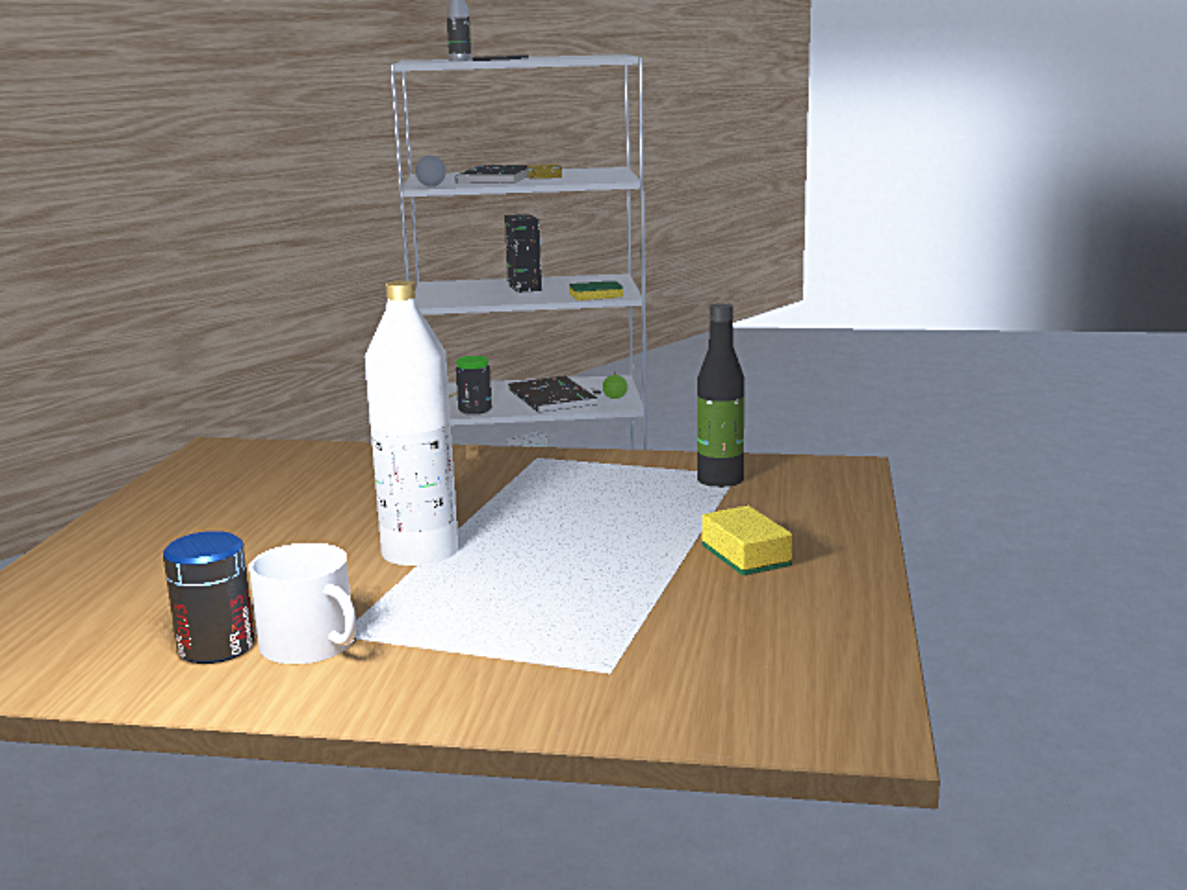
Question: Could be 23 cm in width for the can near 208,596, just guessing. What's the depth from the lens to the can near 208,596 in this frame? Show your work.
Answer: Actual size ~ 7.2 cm
Opposite edges: (168, 602), (248, 592)
Size in pixels = sqrt((248 - 168)**2 + (602 - 592)**2) = 81 px
Focal length ~ 1270 px
Depth = focal length * actual size / size in pixels = 1270 * 7.2 / 81 = 112.9 cm
